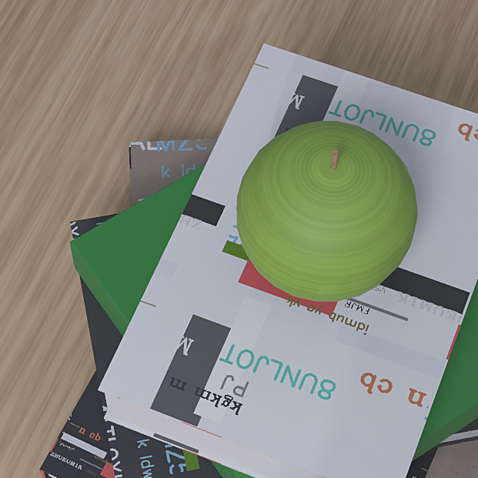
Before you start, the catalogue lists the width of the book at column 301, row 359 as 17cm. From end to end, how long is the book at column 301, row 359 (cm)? 25.2
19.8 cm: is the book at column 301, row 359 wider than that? no
